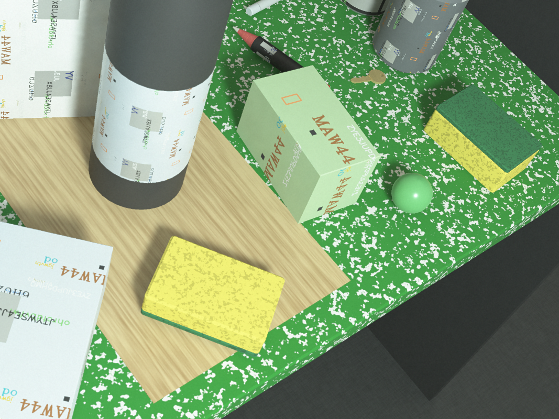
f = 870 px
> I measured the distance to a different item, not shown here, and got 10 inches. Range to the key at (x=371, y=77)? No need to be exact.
38 inches
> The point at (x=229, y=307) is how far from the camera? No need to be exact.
28 inches
